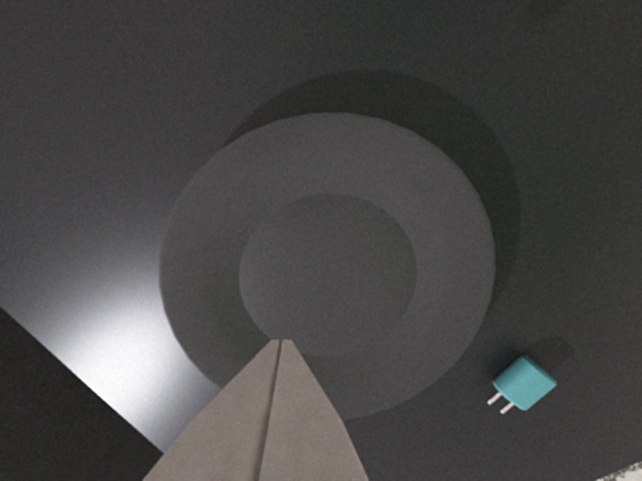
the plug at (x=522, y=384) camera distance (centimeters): 26.1
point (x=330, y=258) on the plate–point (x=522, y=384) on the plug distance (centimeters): 20.6
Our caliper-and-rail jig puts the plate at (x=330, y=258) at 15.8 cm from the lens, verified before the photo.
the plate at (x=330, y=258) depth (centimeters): 15.8
